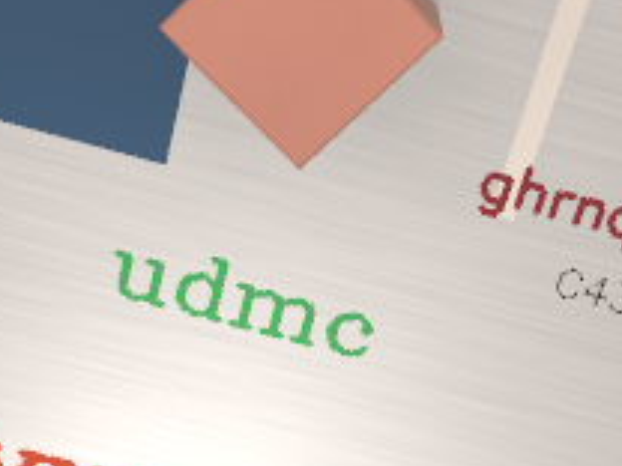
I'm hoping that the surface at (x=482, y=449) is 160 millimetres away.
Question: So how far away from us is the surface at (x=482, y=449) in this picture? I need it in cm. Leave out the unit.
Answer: 24.1

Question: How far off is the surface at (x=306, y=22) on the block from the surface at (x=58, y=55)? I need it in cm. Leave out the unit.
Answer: 5.8

